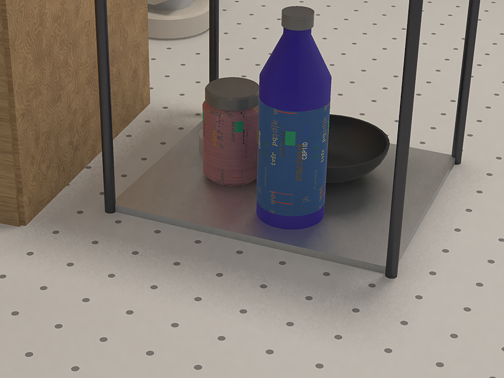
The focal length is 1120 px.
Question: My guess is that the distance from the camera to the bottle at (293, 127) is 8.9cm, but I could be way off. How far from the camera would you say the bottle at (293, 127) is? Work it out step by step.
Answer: True span ≈ 6.7 cm
Opposite edges: (258, 115), (329, 119)
Apparent span = √((329 − 258)² + (119 − 115)²) = 71 px
Distance = focal length × true span ÷ apparent span = 1120 × 6.7 ÷ 71 = 105.7 cm
